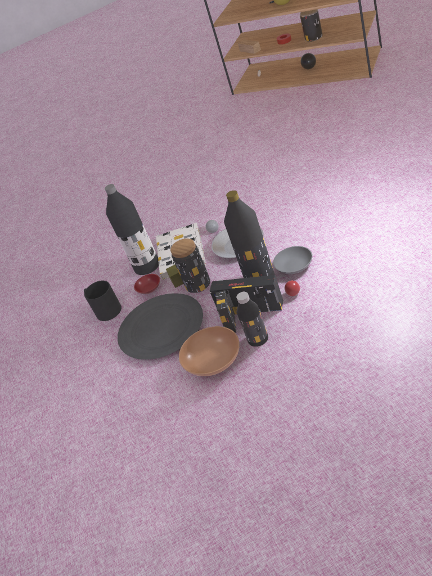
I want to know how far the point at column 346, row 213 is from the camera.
1.98 metres.
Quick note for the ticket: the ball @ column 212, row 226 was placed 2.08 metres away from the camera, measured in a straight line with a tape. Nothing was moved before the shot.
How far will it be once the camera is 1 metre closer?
1.08 metres.
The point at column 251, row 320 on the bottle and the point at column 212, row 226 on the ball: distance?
0.55 metres.
